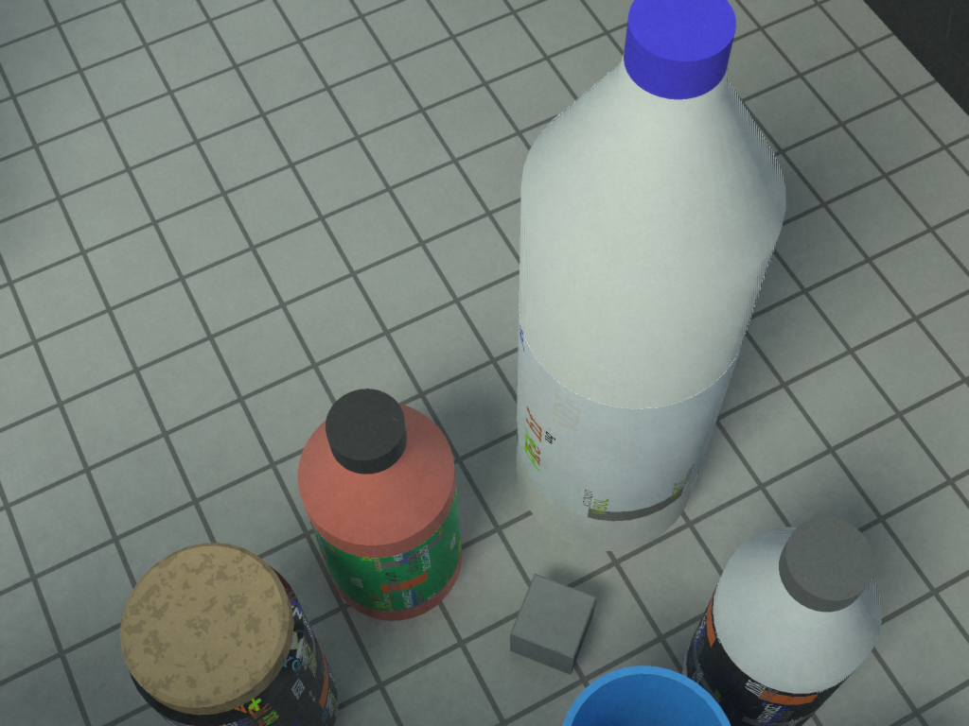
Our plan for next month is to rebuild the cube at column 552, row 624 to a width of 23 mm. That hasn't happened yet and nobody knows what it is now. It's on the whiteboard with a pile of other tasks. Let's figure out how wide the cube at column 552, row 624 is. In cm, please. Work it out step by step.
Distance ≈ 55.7 cm
Edges: (519, 611), (585, 636)
Apparent span = √((585 − 519)² + (636 − 611)²) = 71 px
Focal length ≈ 1260 px
Real span = distance × apparent span / focal length = 55.7 × 71 / 1260 = 3.1 cm
